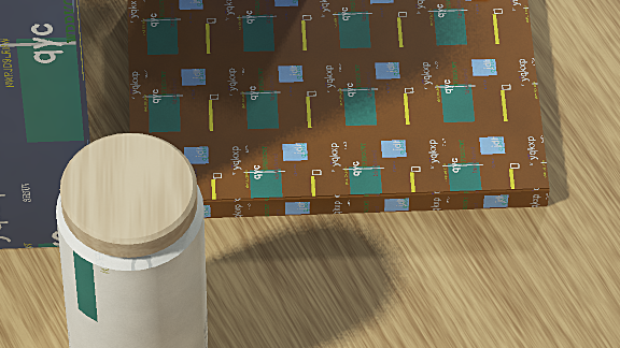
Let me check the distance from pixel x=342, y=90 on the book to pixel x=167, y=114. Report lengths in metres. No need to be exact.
0.1 metres
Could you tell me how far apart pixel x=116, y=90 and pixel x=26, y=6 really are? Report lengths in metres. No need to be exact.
0.2 metres
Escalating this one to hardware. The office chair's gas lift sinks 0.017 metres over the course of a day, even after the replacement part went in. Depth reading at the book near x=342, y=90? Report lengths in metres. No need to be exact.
1.7 metres
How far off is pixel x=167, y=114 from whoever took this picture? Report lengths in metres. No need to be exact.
1.7 metres
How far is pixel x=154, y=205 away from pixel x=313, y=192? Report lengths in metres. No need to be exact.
0.2 metres
